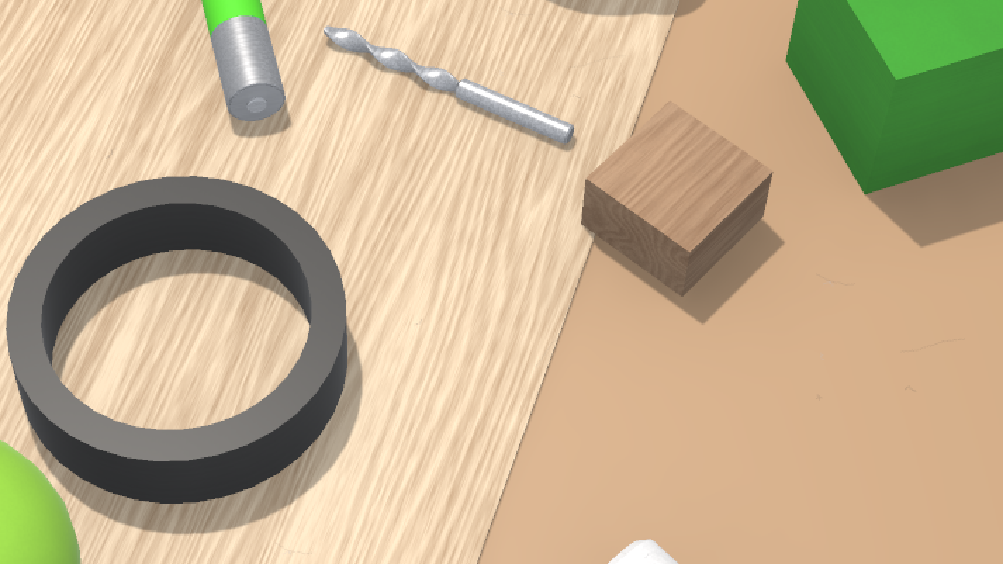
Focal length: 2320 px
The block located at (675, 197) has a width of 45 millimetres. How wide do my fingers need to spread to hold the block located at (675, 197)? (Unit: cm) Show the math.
Real size ≈ 4.5 cm (your figure)
So the width is 4.5 cm.
